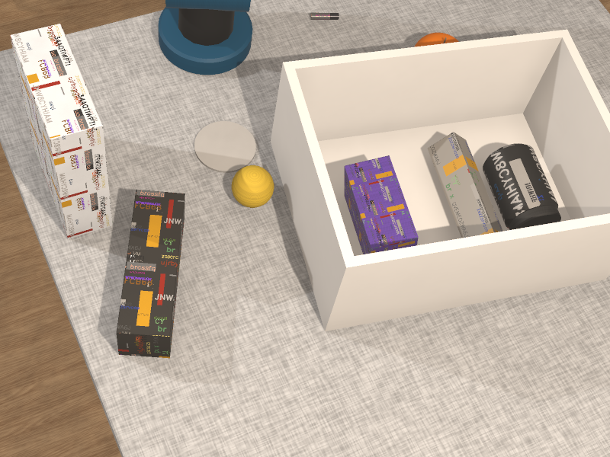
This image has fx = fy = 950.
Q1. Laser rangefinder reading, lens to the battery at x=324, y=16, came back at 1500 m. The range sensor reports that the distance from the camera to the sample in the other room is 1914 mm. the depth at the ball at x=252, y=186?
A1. 1236 mm

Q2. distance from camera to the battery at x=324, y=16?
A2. 1500 m can't be right. It looks like about 1465 mm.

